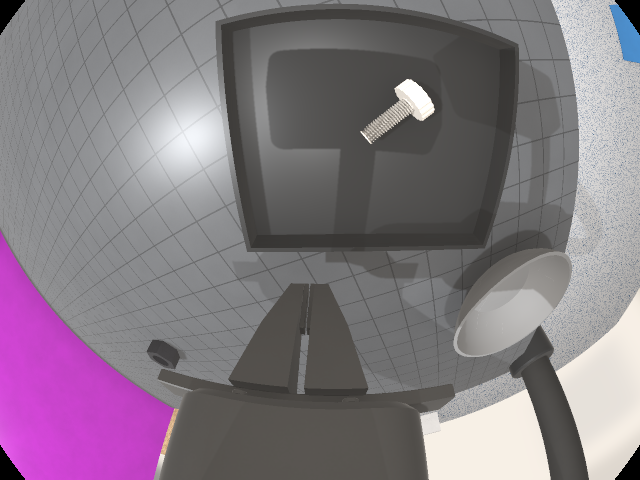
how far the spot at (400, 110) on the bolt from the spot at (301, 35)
58mm
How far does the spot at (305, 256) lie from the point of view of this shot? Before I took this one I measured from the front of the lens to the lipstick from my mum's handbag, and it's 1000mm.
150mm
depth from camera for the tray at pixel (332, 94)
96mm
